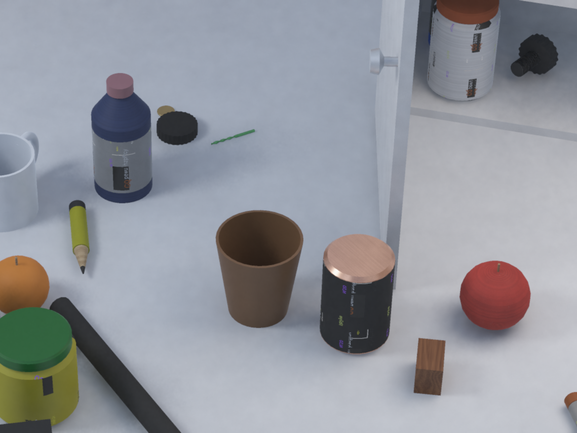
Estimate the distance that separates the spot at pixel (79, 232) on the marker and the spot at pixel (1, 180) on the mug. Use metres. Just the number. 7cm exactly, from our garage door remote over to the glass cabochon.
0.1

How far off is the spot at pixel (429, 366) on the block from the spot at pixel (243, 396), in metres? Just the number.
0.19

